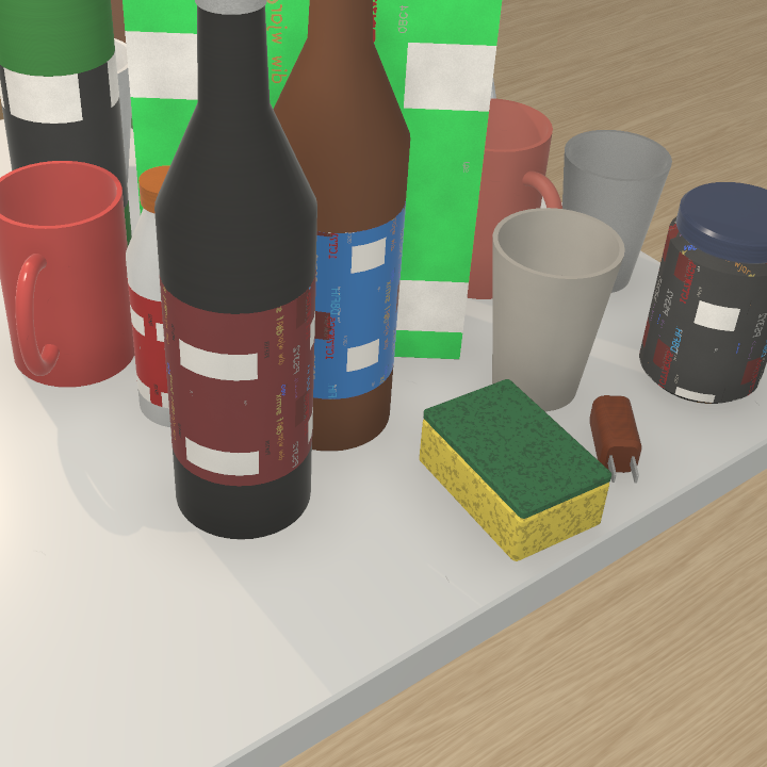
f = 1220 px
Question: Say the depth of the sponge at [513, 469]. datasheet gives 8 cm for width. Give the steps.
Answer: True size ~ 8.0 cm (from the question)
Edge pixels: (465, 510), (557, 424)
Apparent size = sqrt((557 - 465)**2 + (510 - 424)**2) = 126 px
Depth = focal length * true size / apparent size = 1220 * 8.0 / 126 = 77.5 cm
